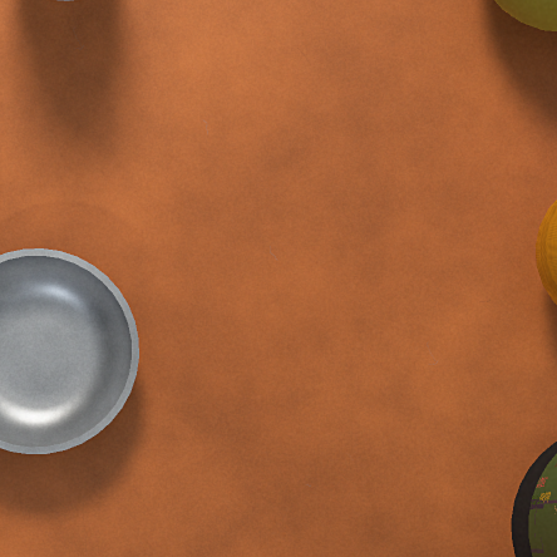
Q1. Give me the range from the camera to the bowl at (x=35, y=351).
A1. about 34.3 inches

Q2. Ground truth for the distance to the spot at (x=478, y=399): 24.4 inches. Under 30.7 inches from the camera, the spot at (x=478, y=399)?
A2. yes

